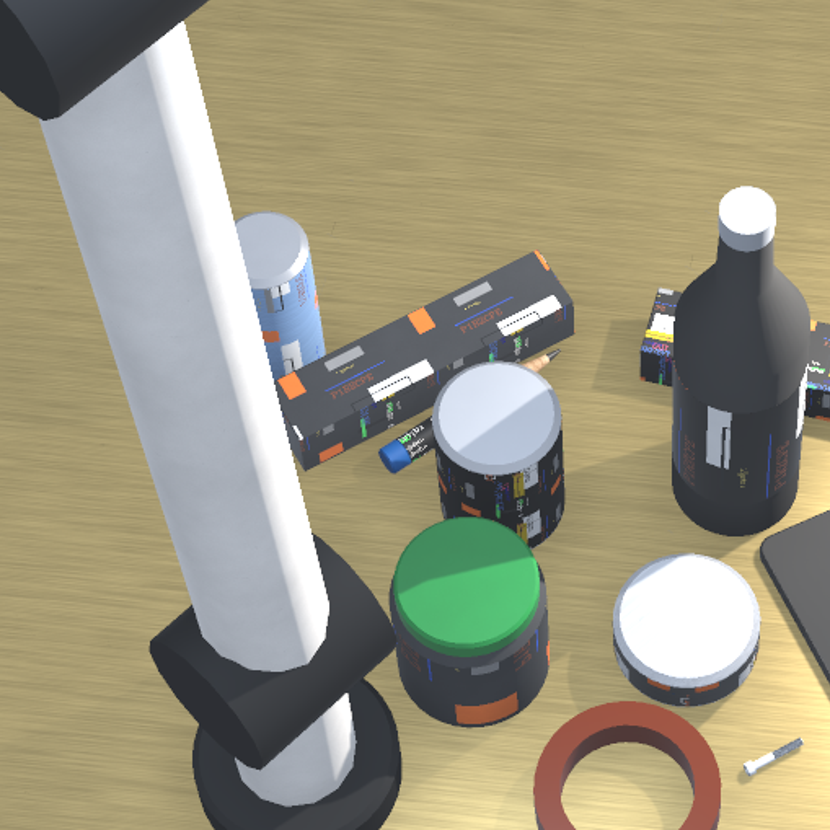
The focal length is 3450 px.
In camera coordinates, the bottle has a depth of 1.89 meters.
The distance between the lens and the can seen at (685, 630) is 1.98 meters.
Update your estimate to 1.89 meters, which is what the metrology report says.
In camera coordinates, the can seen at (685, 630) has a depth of 1.89 meters.
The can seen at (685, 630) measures 0.08 meters across.
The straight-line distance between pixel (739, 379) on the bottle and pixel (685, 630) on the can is 0.17 meters.
